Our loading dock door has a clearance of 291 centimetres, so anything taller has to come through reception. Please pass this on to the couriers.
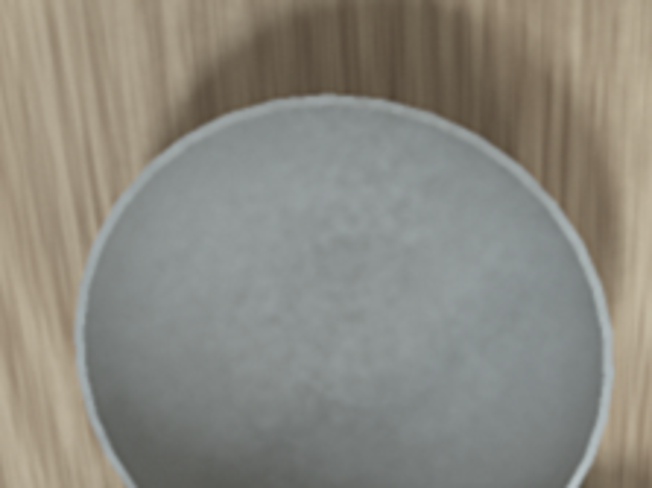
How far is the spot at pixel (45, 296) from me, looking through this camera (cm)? Roughly 37 centimetres
